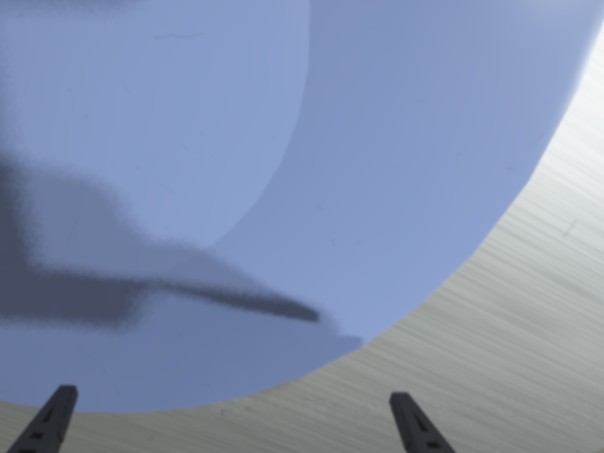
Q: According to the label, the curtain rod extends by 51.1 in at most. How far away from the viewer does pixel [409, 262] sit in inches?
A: 5.3
